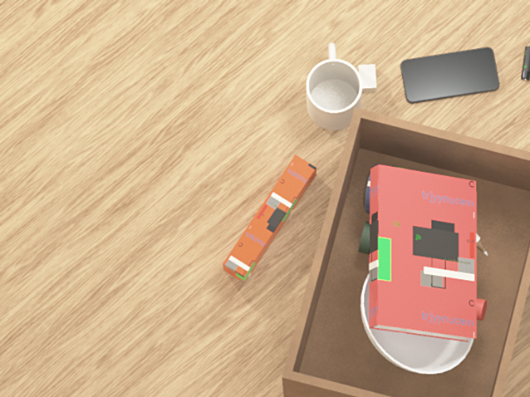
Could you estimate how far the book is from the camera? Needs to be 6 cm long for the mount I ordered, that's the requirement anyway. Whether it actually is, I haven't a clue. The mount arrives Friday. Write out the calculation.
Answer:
Physical span: about 23.4 cm
Edge pixels: (422, 172), (422, 335)
Span in pixels = 335 - 172 = 163 px
Focal length: about 2680 px
Depth = focal length * physical span / span in pixels = 2680 * 23.4 / 163 = 384.7 cm
